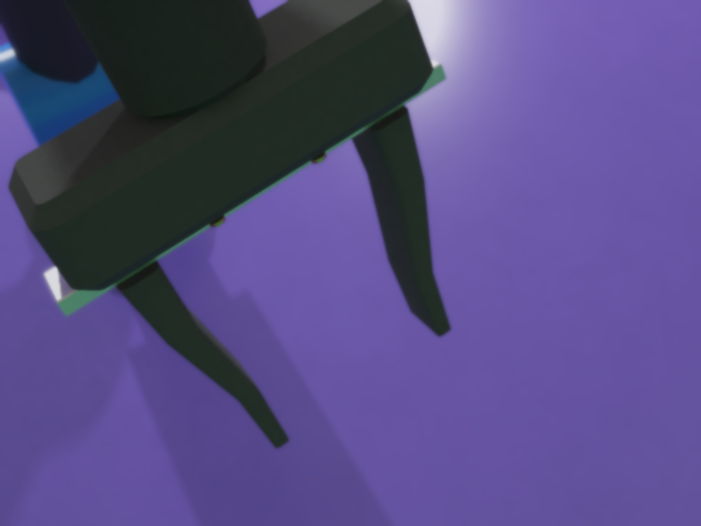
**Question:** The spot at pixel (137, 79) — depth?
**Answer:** ~0.254 m.

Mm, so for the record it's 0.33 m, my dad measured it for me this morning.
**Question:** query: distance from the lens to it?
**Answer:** 0.33 m.

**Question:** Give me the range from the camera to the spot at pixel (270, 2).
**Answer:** ~1.256 m.

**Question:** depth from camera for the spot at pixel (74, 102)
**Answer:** ~0.938 m.

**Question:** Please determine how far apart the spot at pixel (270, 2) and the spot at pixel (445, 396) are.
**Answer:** ~0.581 m.

